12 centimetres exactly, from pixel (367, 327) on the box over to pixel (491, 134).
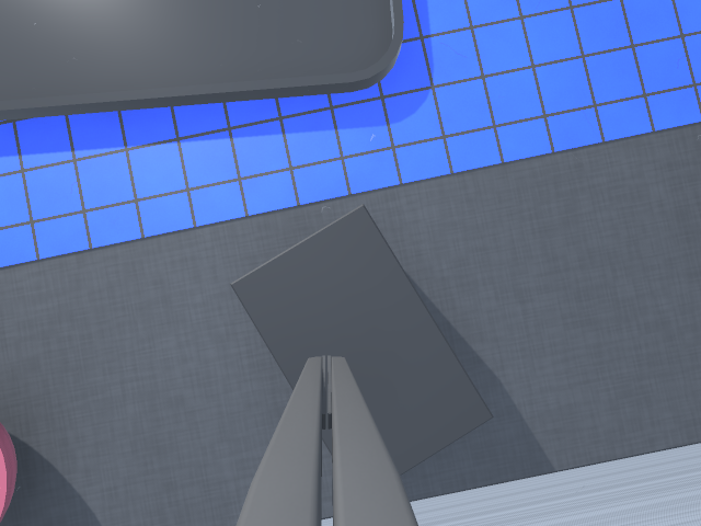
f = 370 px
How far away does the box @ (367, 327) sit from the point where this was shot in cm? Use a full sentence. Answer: The box @ (367, 327) sits 14.5 centimetres from the camera.
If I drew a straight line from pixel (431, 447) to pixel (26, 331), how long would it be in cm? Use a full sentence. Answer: The Euclidean distance from pixel (431, 447) to pixel (26, 331) measures 20 centimetres.
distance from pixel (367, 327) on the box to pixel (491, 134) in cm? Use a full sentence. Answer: The 3D distance between pixel (367, 327) on the box and pixel (491, 134) comes to 12 centimetres.
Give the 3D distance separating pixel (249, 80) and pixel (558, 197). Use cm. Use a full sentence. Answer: In the real scene, pixel (249, 80) and pixel (558, 197) are separated by 16.7 centimetres, point to point.
